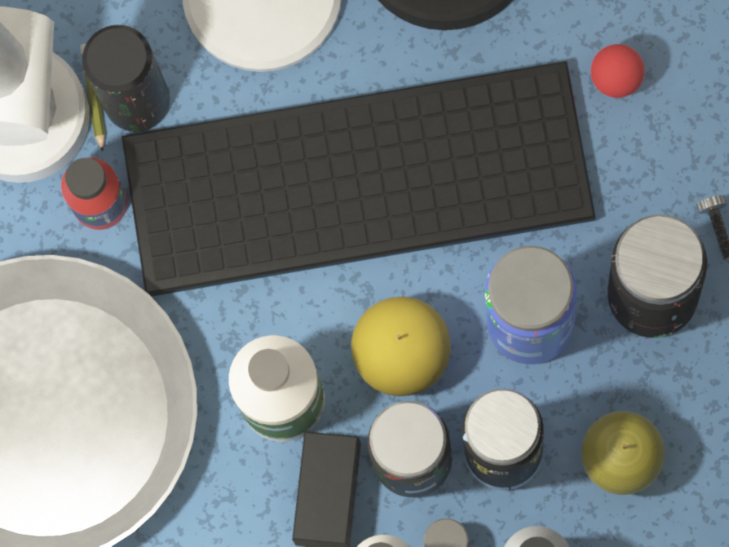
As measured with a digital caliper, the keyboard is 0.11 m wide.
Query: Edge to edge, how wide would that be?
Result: 0.11 m
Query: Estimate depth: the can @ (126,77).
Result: approx. 2.05 m
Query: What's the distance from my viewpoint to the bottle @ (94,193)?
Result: approx. 2.07 m
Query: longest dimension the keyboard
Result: approx. 0.3 m
